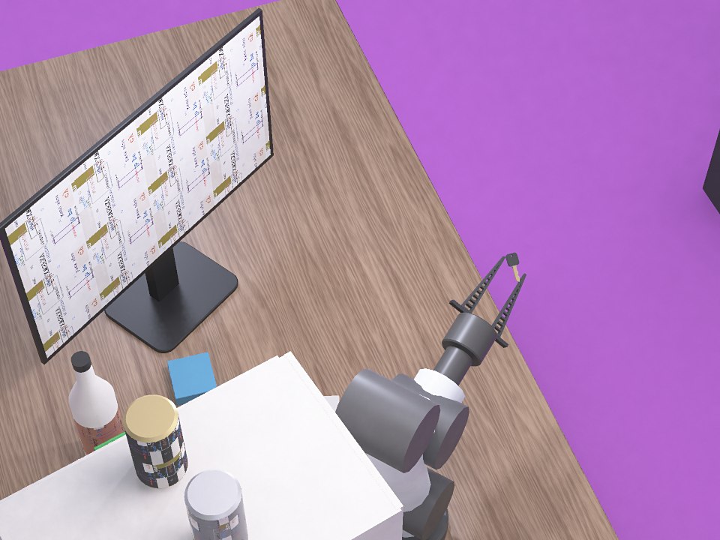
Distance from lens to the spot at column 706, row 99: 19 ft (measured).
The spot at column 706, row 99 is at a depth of 19 ft.
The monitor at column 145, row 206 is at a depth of 11 ft.
